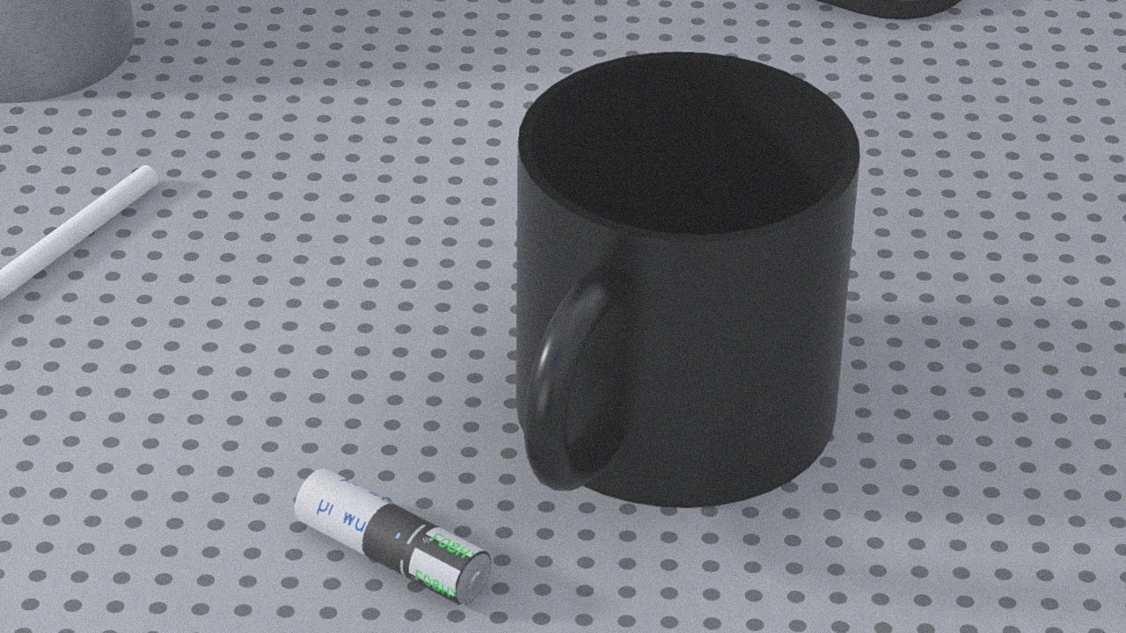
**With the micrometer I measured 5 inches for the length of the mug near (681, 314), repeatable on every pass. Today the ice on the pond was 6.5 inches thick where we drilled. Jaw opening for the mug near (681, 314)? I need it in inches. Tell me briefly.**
3.5 inches

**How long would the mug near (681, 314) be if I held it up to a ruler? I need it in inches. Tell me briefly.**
According to the information above, 5 inches.

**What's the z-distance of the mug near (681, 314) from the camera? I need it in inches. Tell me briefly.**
That's 29.5 inches.

